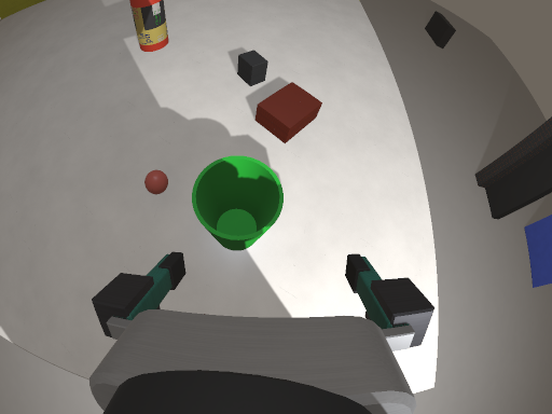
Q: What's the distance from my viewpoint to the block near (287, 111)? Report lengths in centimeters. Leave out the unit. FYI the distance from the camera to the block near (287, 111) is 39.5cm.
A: 39.5
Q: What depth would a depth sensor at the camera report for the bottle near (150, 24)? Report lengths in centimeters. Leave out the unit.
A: 40.3
